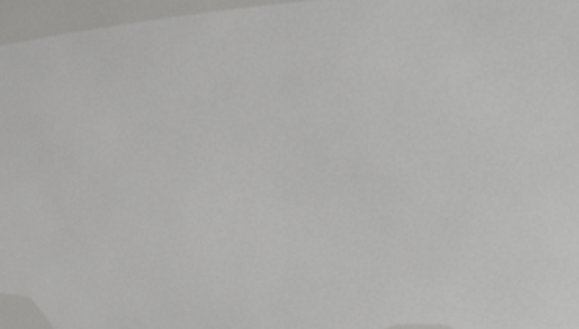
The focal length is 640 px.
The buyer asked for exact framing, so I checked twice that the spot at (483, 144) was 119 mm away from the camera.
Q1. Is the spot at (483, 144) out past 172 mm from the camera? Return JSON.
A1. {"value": false}

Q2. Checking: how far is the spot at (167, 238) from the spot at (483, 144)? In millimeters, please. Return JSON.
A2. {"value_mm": 70}

